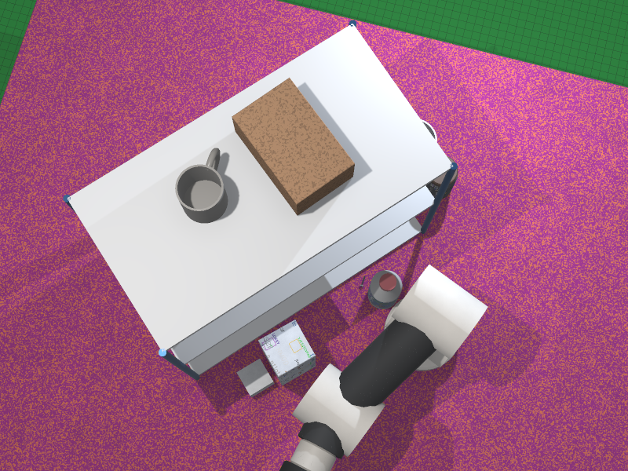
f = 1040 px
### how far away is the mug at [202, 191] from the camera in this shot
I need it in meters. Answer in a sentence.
The range from the camera to the mug at [202, 191] is 1.53 meters.

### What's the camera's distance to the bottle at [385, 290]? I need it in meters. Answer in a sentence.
The distance from the camera to the bottle at [385, 290] is 1.81 meters.

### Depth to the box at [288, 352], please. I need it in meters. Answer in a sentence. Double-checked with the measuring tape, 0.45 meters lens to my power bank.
The camera depth at the box at [288, 352] is 1.72 meters.

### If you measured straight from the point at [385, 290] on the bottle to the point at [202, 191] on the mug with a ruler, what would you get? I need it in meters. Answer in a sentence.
In the real scene, the point at [385, 290] on the bottle and the point at [202, 191] on the mug are separated by 0.43 meters, point to point.

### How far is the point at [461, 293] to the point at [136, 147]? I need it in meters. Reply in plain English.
Straight-line distance, the point at [461, 293] to the point at [136, 147]: 0.73 meters.

